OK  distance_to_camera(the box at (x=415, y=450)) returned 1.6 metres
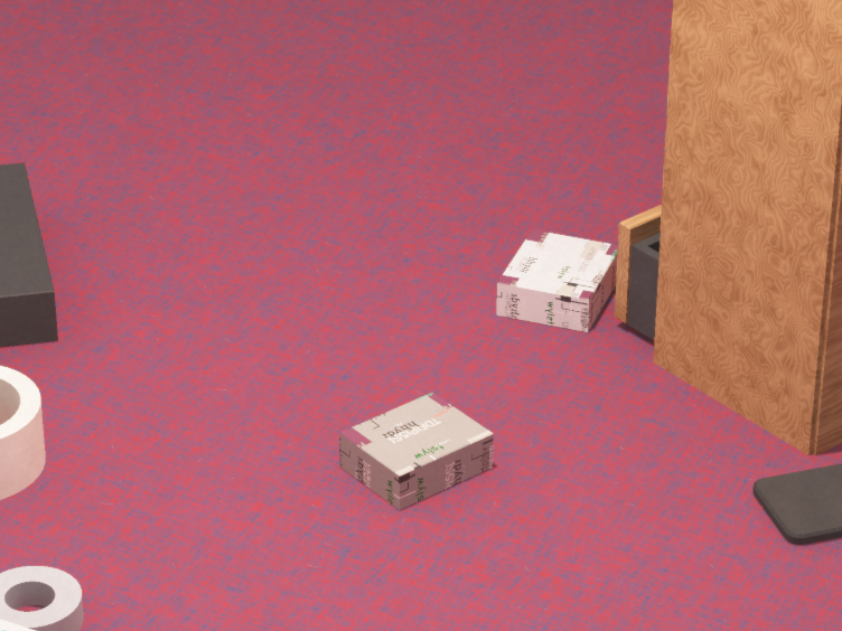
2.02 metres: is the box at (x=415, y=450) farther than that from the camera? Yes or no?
no
